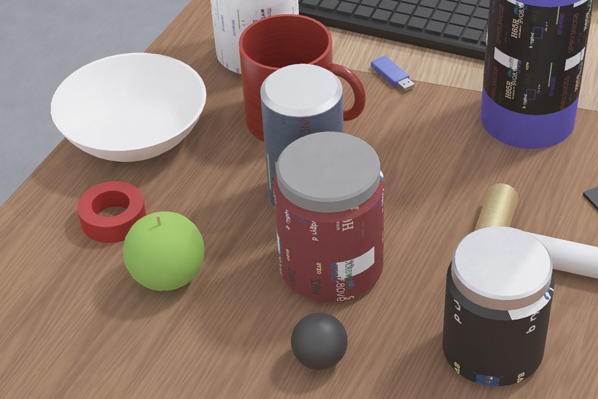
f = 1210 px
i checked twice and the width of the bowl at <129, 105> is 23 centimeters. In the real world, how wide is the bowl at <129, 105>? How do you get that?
Real size ≈ 23.0 cm (from the question)
So the width is 23.0 cm.
